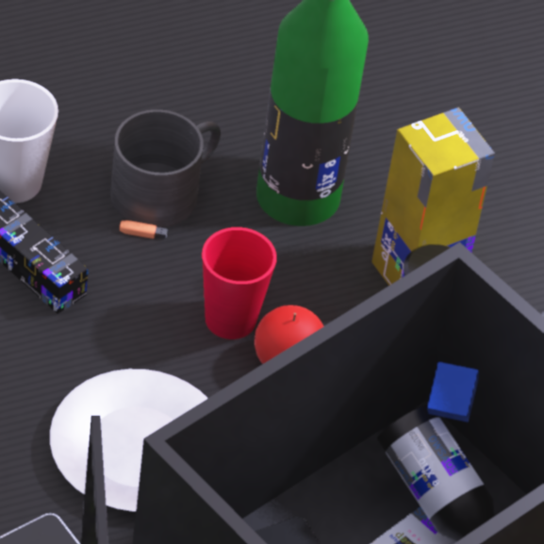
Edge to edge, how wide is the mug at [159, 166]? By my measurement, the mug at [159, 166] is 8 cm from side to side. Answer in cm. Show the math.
True size = 8.0 cm (your figure)
There's nothing to calculate: the width is 8.0 cm.
